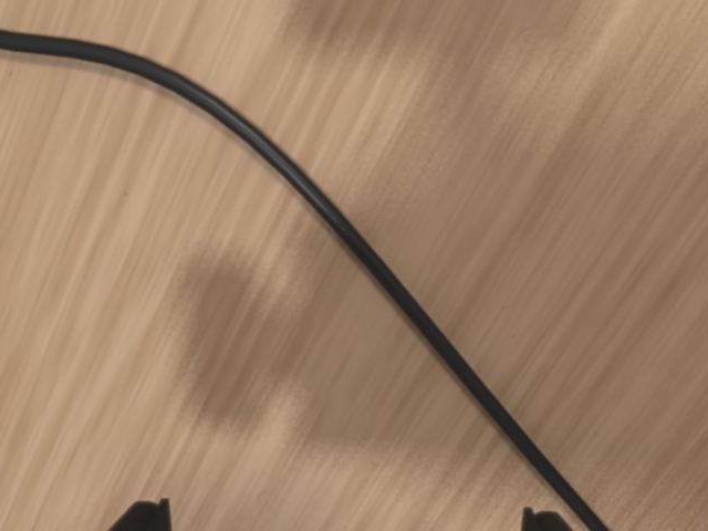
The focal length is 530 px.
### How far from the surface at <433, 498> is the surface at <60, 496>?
The distance is about 12 cm.

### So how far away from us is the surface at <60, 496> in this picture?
Roughly 17.2 cm from the viewpoint.

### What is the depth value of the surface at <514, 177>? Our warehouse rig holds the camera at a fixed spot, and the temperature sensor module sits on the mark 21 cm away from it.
About 14.6 cm.

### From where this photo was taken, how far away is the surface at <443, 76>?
Roughly 14 cm from the viewpoint.

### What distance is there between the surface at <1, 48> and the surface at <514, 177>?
It comes to 13.8 cm.

